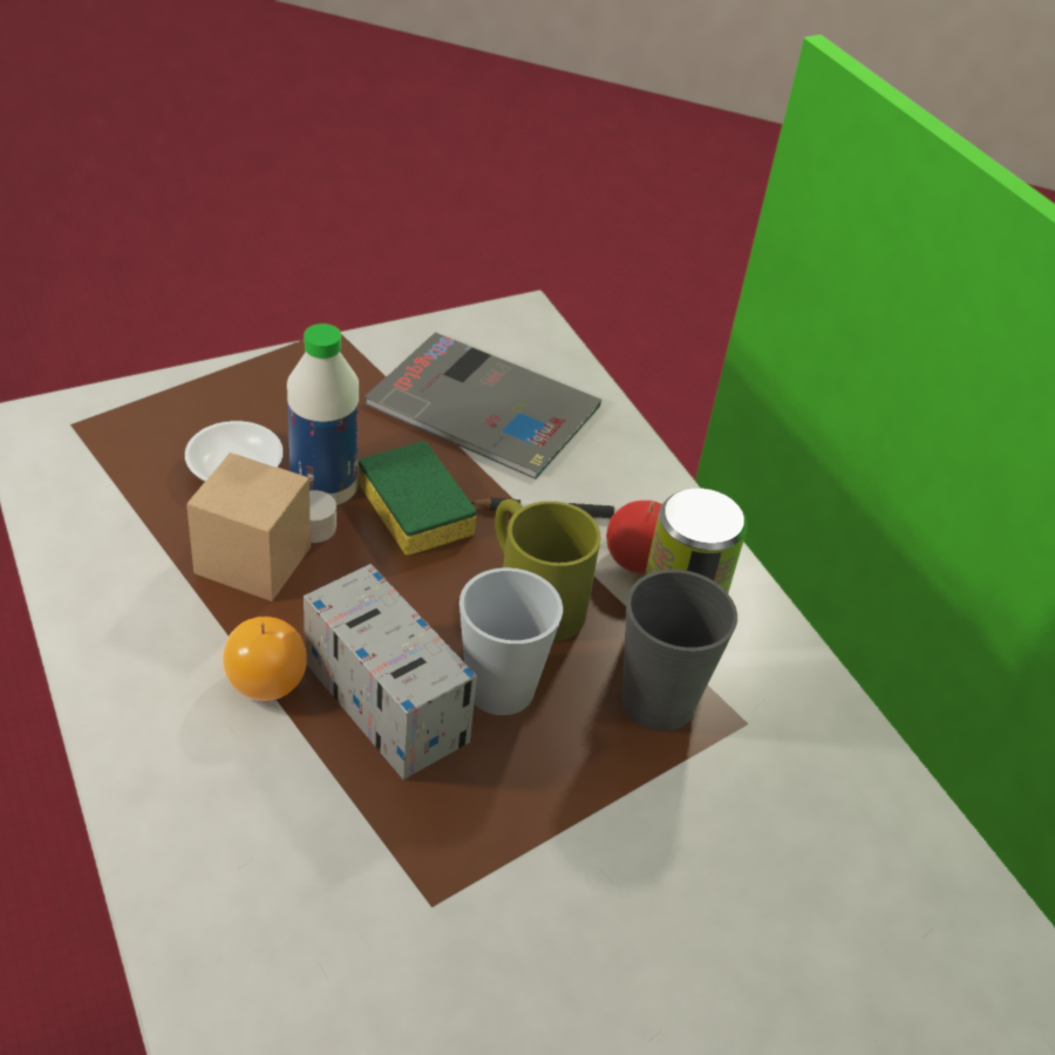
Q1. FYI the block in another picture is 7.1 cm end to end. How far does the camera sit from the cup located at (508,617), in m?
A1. 1.052 metres.

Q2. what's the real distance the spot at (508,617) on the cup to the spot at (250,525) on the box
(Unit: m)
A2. 0.214 metres.

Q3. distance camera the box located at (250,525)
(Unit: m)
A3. 1.078 metres.

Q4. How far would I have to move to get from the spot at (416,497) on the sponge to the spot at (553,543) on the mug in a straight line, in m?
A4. 0.131 metres.

